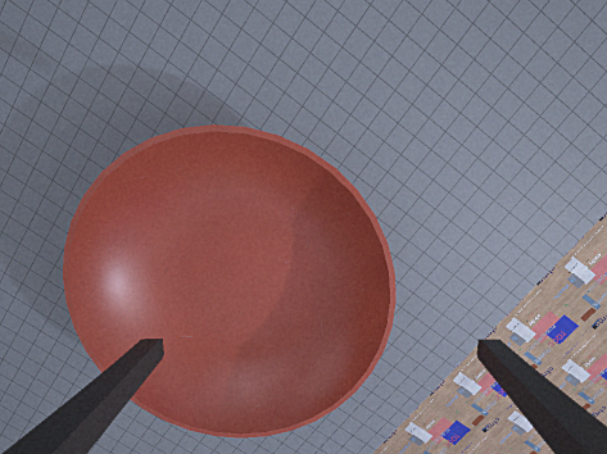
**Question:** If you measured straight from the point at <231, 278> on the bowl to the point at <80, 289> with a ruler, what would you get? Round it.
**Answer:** 3in

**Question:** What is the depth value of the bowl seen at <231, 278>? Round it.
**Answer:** About 9in from the camera.

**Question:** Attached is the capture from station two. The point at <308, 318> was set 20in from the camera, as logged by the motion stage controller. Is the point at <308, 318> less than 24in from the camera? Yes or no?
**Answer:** Yes

